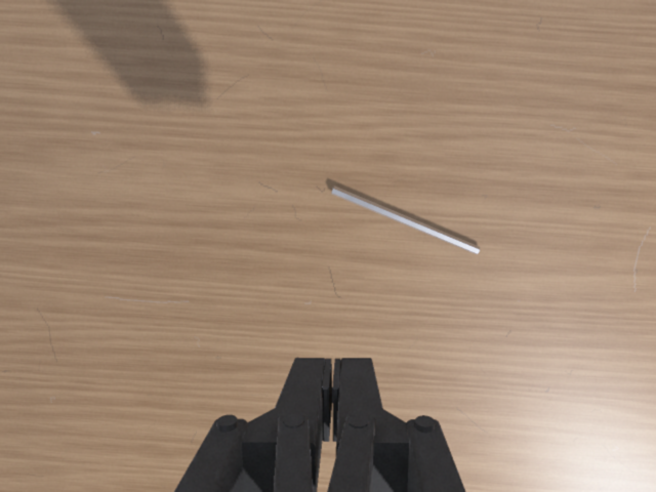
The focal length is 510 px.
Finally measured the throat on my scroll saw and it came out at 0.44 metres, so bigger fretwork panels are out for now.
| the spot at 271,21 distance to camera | 0.193 metres |
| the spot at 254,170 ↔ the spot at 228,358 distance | 0.087 metres |
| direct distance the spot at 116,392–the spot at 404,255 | 0.149 metres |
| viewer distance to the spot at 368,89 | 0.197 metres |
